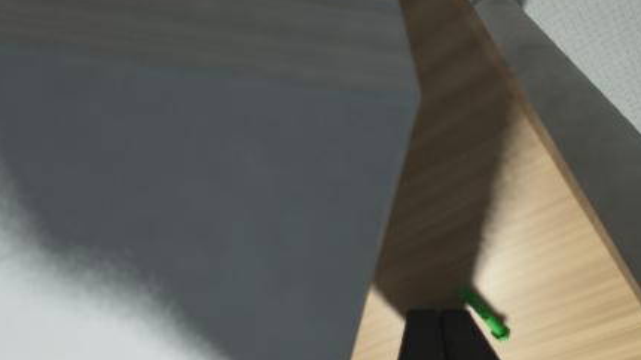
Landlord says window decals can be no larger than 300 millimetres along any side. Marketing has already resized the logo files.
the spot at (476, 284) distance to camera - 111 millimetres
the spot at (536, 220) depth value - 95 millimetres
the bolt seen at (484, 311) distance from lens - 112 millimetres
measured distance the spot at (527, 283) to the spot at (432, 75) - 66 millimetres
